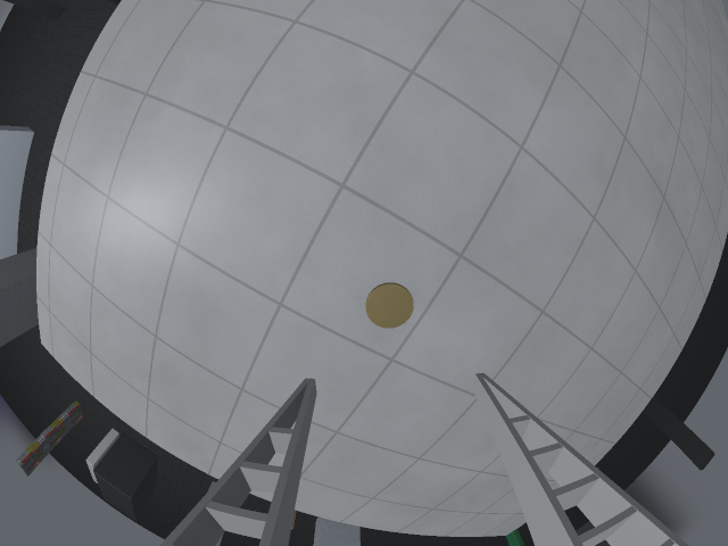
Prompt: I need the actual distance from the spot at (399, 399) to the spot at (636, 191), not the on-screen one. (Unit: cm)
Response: The Euclidean distance from the spot at (399, 399) to the spot at (636, 191) measures 19 cm.

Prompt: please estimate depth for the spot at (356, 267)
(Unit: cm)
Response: The spot at (356, 267) is at a depth of 12 cm.

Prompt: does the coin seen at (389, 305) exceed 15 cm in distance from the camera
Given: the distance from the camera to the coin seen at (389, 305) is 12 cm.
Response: no

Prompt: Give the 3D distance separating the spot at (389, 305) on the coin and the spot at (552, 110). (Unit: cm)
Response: The spot at (389, 305) on the coin and the spot at (552, 110) are 12 cm apart.

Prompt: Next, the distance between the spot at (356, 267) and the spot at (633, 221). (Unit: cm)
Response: The 3D distance between the spot at (356, 267) and the spot at (633, 221) comes to 16 cm.

